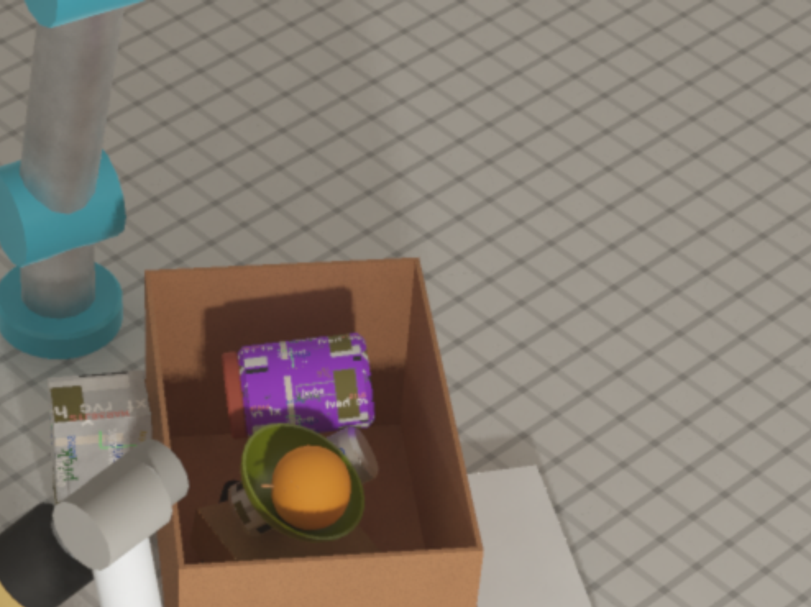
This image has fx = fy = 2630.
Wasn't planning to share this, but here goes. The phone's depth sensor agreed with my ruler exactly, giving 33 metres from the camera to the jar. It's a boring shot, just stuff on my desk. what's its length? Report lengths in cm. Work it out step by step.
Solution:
33 metres can't be right, so I'll go by the picture.
Distance ≈ 238.9 cm
Endpoints: (228, 396), (369, 379)
Size in pixels = √((369 - 228)² + (396 - 379)²) = 142 px
Physical size = distance × size in pixels / focal length = 238.9 × 142 / 2630 = 12.9 cm
